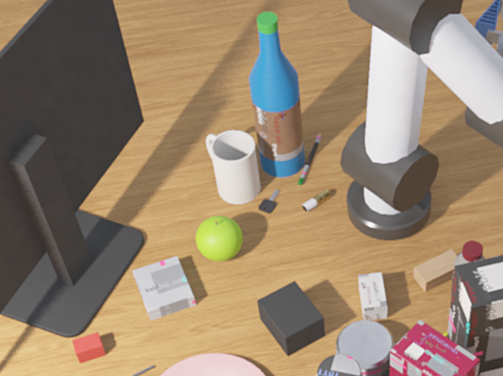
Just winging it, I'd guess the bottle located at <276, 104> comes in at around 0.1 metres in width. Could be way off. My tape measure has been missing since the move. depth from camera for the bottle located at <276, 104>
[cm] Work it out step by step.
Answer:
Actual size ~ 7.2 cm
Edge pixels: (251, 96), (298, 92)
Size in the image = sqrt((298 - 251)**2 + (96 - 92)**2) = 47 px
Focal length ~ 1030 px
Depth = focal length * actual size / size in the image = 1030 * 7.2 / 47 = 157.8 cm
